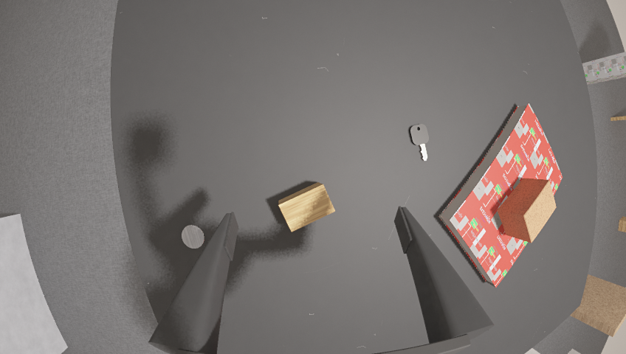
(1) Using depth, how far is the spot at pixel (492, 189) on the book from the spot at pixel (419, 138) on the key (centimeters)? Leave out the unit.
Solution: 11.3
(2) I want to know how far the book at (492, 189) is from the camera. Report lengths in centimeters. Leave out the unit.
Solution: 26.1
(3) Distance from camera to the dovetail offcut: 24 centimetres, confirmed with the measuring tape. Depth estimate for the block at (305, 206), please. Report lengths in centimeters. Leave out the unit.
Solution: 22.7
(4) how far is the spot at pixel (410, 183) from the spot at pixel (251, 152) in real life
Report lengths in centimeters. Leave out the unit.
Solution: 16.8
